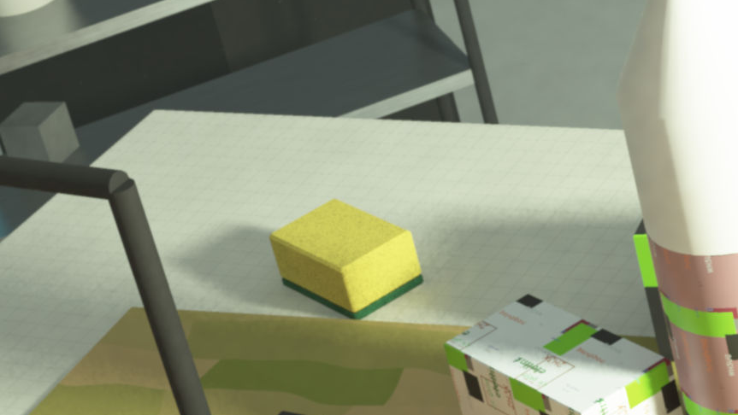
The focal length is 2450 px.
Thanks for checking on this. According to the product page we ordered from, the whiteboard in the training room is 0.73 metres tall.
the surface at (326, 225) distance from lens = 1.61 metres.
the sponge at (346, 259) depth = 1.56 metres.
